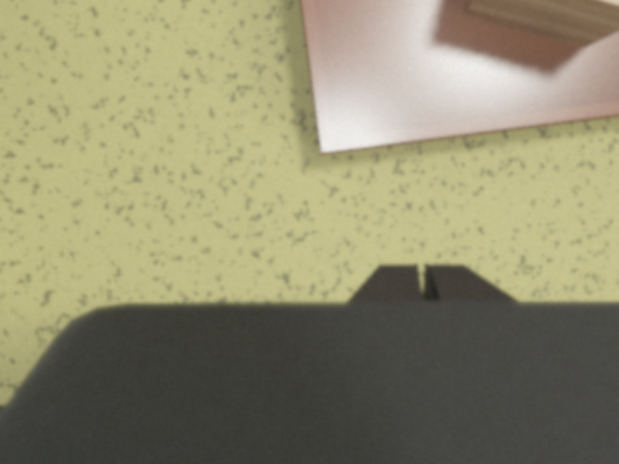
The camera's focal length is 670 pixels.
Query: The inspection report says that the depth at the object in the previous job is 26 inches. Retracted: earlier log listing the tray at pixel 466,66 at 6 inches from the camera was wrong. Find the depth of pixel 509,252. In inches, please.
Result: about 8 inches
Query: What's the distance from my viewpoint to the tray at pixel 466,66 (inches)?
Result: about 7 inches
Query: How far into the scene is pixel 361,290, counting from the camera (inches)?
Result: about 4 inches
